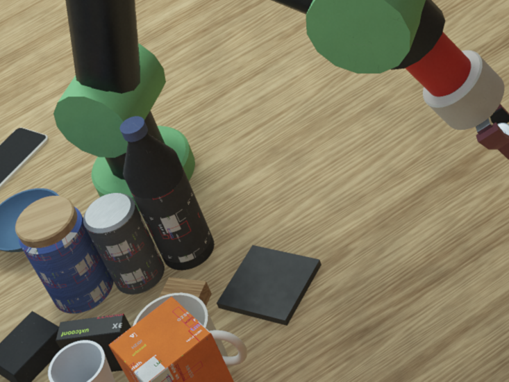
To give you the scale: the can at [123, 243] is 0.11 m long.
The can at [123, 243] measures 0.05 m across.
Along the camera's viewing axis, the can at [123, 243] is 1.11 m out.
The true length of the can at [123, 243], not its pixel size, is 0.11 m.
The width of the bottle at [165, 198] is 0.06 m.
